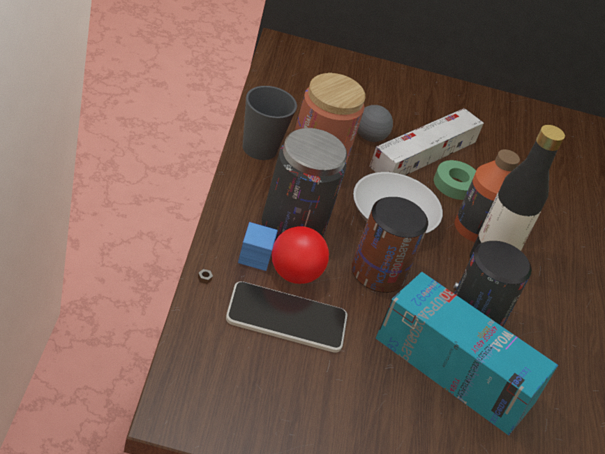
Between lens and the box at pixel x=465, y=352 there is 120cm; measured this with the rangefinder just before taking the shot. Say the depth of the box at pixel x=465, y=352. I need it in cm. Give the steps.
Distance ≈ 120.0 cm (as stated)
No estimate is needed, so the answer is 120.0 cm.
